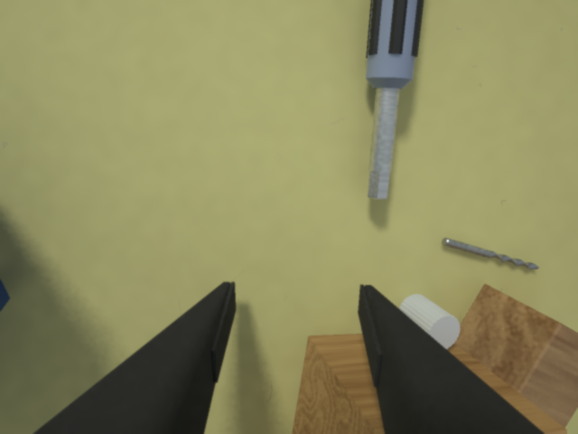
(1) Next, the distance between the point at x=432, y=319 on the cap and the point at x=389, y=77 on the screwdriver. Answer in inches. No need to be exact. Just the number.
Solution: 4
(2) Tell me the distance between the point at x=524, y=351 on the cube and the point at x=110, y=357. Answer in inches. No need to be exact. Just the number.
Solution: 6
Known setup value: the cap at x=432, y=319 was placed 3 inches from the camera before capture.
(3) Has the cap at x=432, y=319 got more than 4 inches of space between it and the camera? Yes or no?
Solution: no
